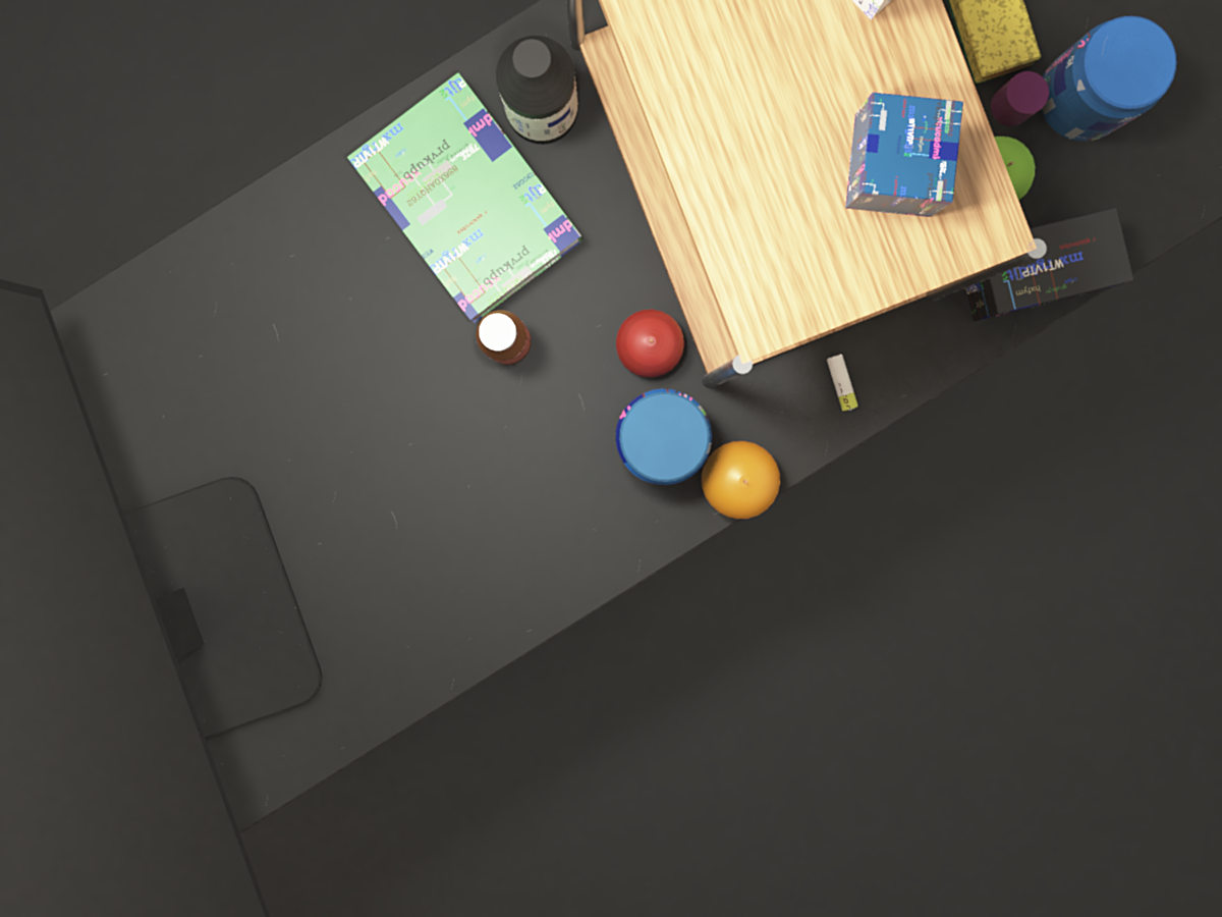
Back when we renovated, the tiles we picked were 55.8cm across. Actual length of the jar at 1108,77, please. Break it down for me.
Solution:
Depth ≈ 105.9 cm
Opposite edges: (1046, 118), (1168, 37)
Size in pixels = √((1168 - 1046)² + (118 - 37)²) = 146 px
Focal length ≈ 1230 px
Real size = depth · size in pixels / focal length = 105.9 · 146 / 1230 = 12.6 cm
